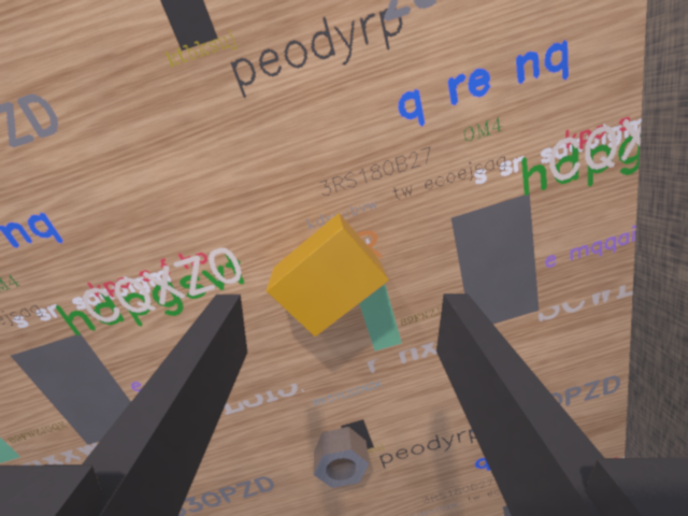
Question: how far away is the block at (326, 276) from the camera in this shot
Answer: ~0.143 m

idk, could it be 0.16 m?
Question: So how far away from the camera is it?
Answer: ~0.143 m

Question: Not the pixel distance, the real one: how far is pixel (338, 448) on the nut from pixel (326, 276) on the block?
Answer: ~0.128 m

